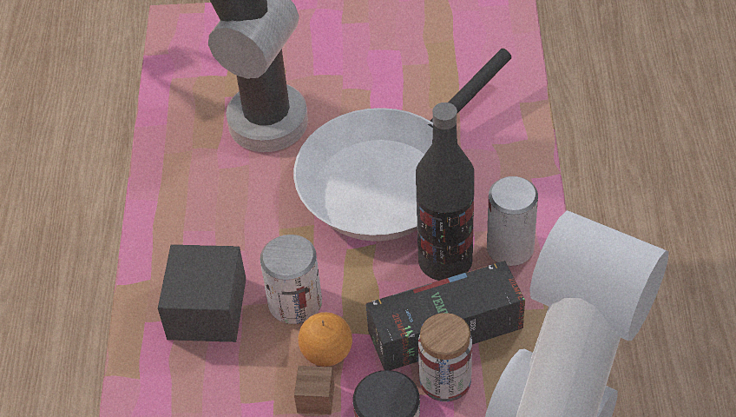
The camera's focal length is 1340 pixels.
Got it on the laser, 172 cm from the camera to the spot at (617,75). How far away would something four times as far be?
It works out to 688 cm.
